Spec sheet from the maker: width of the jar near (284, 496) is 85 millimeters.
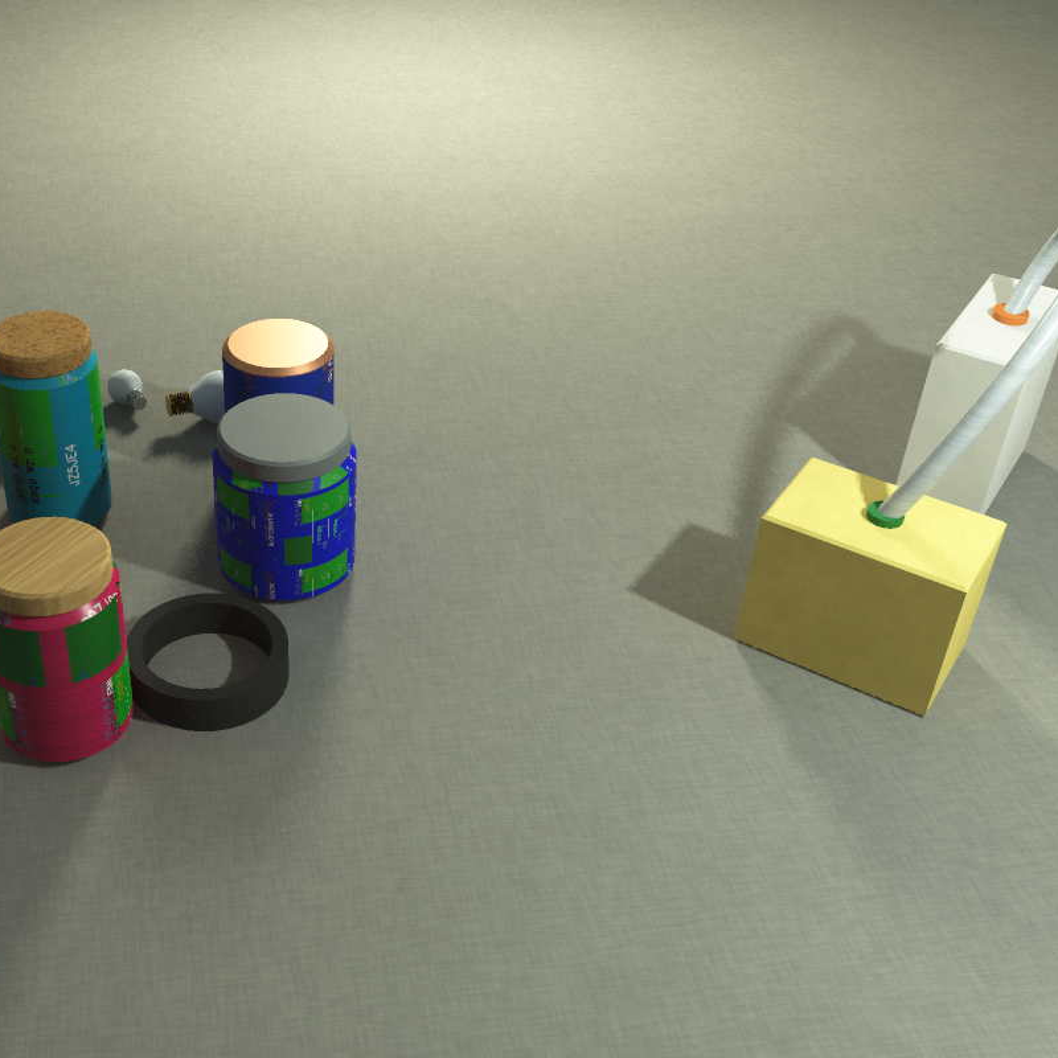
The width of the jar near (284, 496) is 85 millimeters.
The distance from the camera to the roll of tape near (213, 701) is 808 millimeters.
